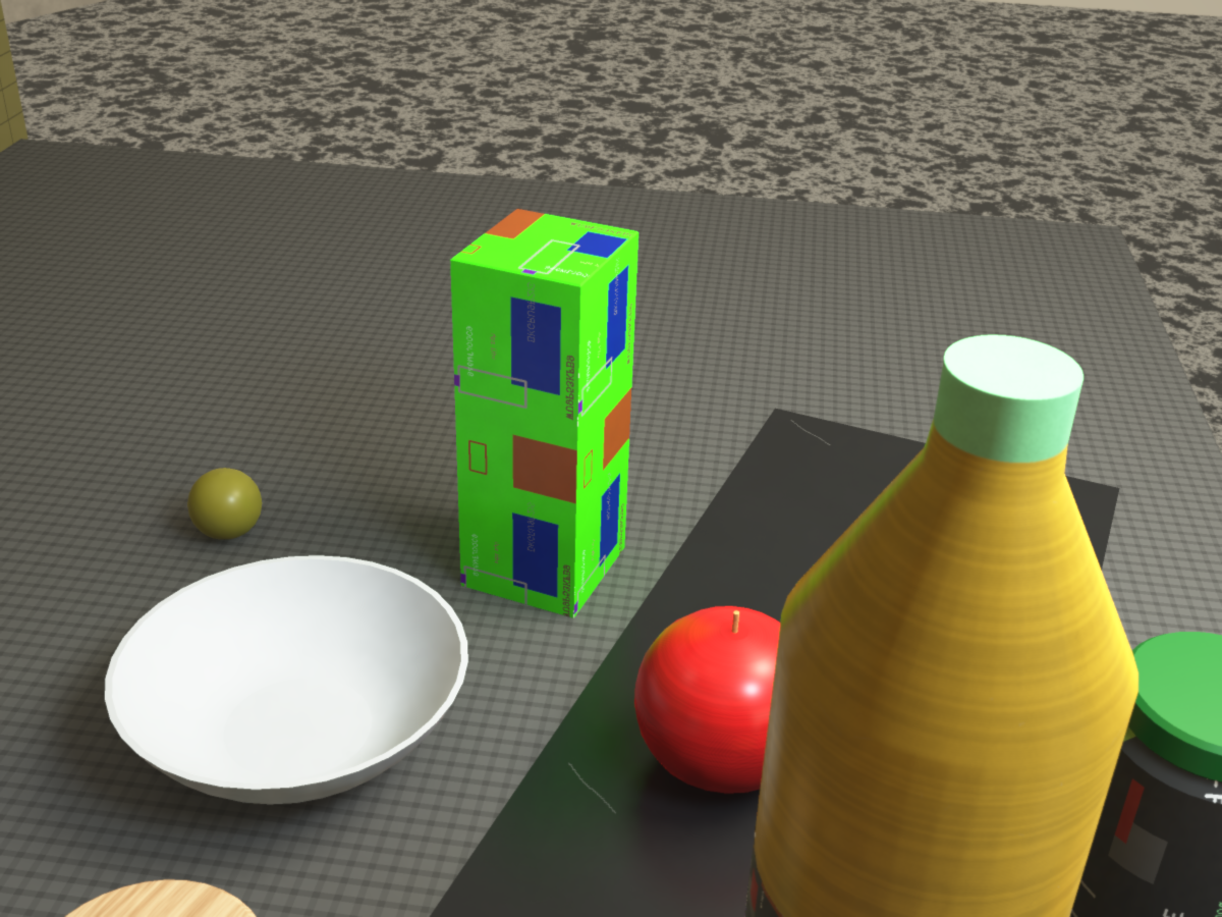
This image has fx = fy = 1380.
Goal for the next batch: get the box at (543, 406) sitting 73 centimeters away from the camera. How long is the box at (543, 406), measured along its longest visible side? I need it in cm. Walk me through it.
Distance ≈ 70.6 cm
Edge pixels: (528, 604), (545, 214)
Span in pixels = √((545 - 528)² + (604 - 214)²) = 390 px
True span = distance · span in pixels / focal length = 70.6 · 390 / 1380 = 20.0 cm
